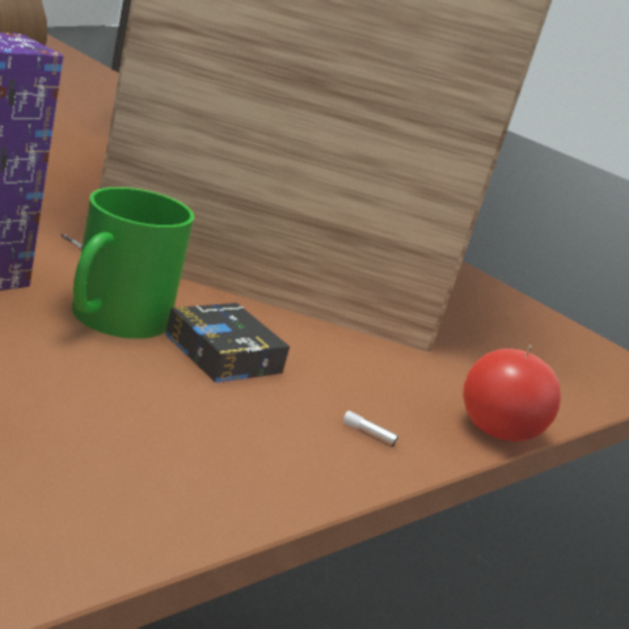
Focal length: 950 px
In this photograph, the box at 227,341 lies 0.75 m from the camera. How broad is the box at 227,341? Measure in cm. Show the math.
Distance from the camera = 75.0 cm (given)
Edges: (177, 346), (280, 338)
Size in pixels = √((280 - 177)² + (346 - 338)²) = 103 px
Physical size = distance from the camera · size in pixels / focal length = 75.0 · 103 / 950 = 8.1 cm
